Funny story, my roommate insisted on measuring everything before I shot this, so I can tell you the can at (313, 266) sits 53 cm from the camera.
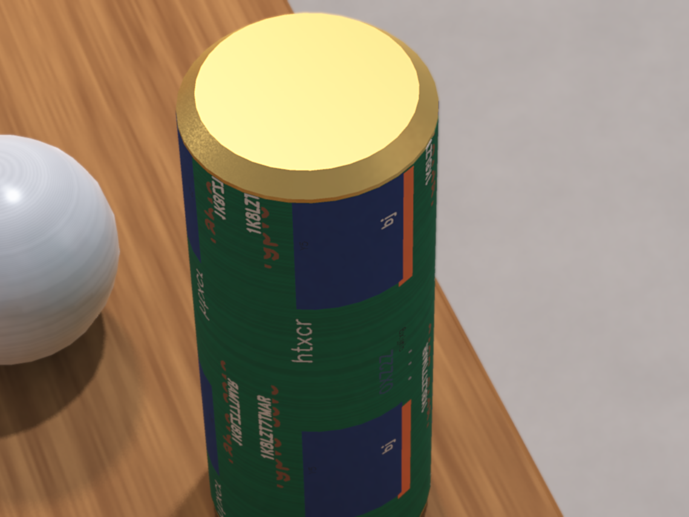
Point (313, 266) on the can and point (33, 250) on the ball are 12.1 cm apart.
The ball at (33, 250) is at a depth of 62.6 cm.
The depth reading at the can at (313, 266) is 53 cm.
